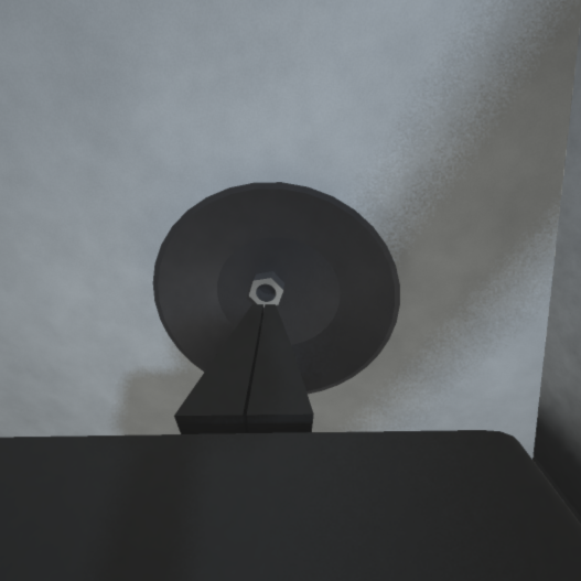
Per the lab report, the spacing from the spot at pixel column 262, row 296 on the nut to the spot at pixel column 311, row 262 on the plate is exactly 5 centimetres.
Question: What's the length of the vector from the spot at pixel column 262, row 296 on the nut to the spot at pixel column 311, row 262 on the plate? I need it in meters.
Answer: 0.05 m.

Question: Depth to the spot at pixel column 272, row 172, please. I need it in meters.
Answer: About 0.181 m.

